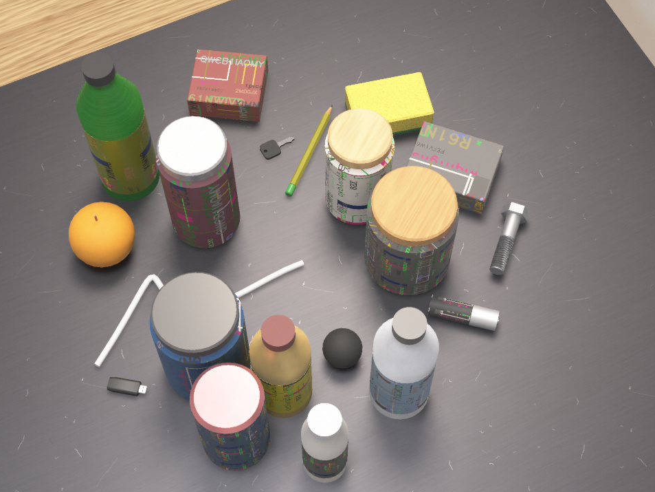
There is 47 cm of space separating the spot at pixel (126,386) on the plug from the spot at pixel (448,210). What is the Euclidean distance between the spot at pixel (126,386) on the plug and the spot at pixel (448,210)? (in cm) 47 cm
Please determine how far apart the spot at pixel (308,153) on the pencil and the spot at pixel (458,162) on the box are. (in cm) 21 cm
